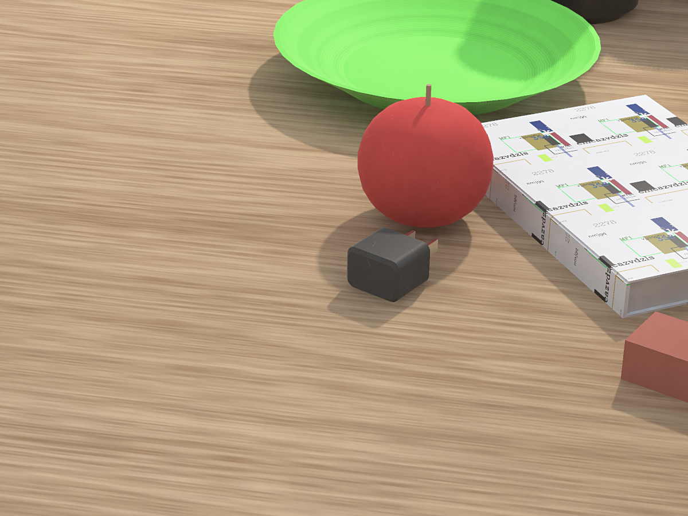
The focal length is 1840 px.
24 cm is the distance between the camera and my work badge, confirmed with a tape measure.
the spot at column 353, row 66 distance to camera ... 105 cm
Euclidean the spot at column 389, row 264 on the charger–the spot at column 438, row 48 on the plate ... 29 cm
